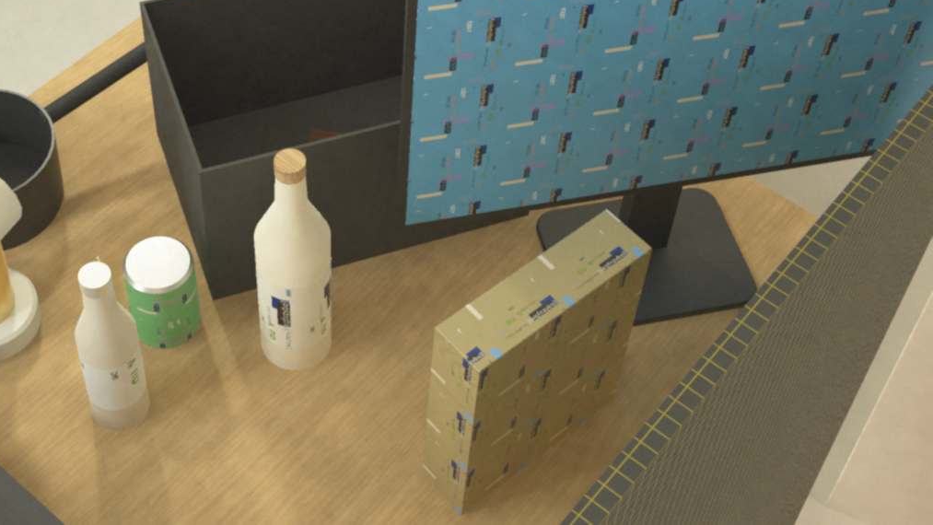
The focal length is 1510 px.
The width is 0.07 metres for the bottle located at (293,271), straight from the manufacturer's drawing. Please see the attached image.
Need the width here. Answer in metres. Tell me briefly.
Based on your figure, 0.07 metres.
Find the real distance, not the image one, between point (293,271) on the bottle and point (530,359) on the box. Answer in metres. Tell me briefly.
Straight line: 0.25 metres.
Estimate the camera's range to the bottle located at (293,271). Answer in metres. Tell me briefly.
1.42 metres from the camera.
